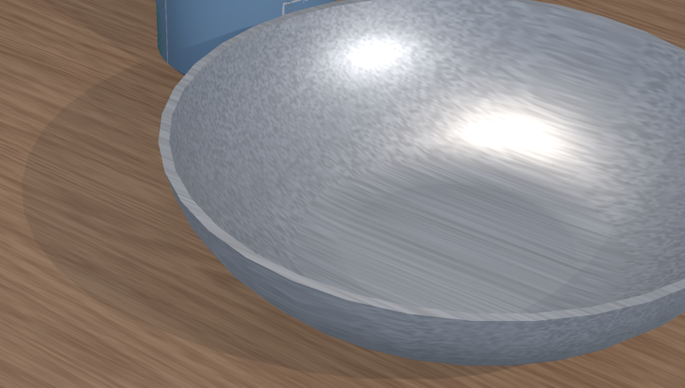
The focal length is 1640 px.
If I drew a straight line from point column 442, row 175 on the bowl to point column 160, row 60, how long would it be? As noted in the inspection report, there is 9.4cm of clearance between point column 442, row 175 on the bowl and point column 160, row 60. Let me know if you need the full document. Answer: Measured point to point, point column 442, row 175 on the bowl and point column 160, row 60 are 9.4cm apart.
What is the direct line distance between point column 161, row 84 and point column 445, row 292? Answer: The segment joining point column 161, row 84 and point column 445, row 292 has a length of 11.6cm.
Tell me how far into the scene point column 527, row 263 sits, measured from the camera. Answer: The z-distance from the camera to point column 527, row 263 is 36.5cm.
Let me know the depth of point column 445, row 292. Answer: Measured from the camera, point column 445, row 292 is 35.5cm away.
